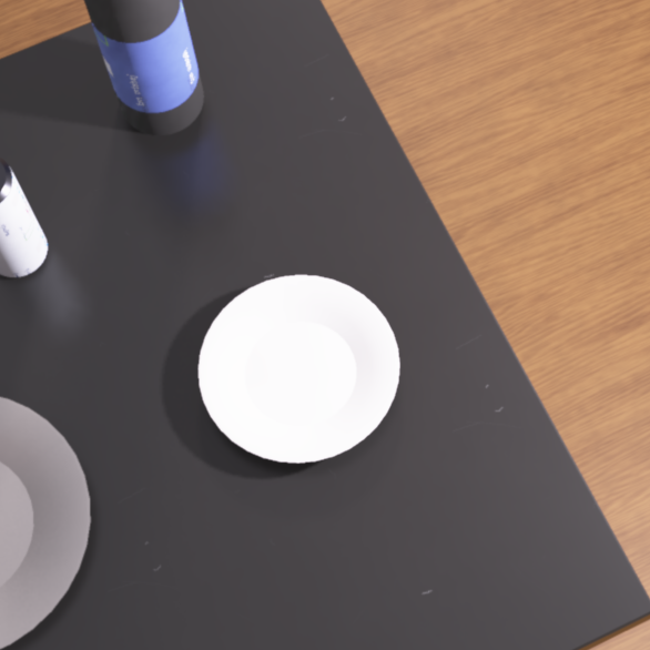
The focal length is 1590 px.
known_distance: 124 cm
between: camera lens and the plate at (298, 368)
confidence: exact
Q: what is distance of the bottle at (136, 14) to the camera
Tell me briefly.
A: That's 117 cm.
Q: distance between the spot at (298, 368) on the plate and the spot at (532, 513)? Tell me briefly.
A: It comes to 21 cm.
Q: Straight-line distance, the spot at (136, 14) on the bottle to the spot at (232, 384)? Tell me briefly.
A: I get 29 cm.
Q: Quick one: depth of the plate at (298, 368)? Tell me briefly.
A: The camera is 124 cm from the plate at (298, 368).
